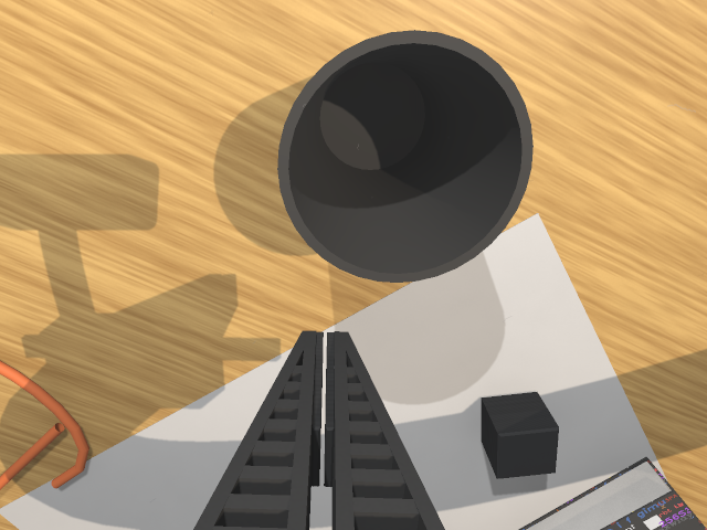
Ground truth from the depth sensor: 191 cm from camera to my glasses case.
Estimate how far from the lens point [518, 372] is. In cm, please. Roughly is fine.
roughly 29 cm
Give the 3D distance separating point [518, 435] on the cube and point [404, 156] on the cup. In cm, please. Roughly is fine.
roughly 14 cm
